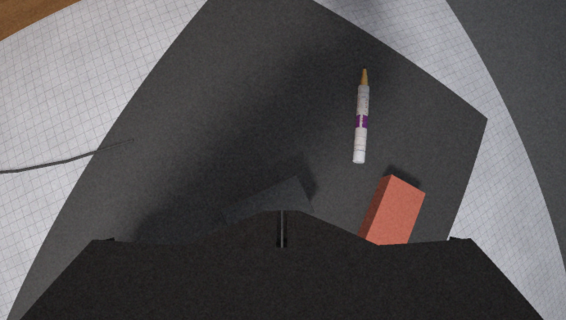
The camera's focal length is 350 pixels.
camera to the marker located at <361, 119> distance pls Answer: Maybe 409 millimetres.
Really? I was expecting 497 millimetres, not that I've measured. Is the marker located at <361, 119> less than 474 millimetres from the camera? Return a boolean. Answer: True
